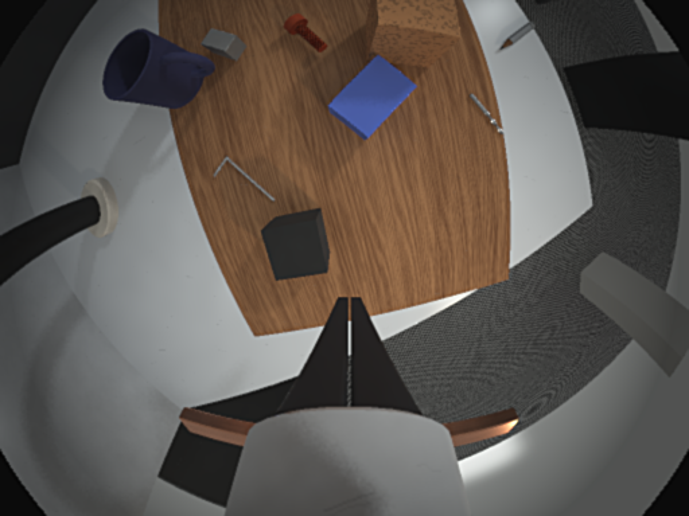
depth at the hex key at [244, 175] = 233mm
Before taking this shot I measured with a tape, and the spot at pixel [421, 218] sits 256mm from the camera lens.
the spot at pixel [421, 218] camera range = 256mm
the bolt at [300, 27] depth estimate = 160mm
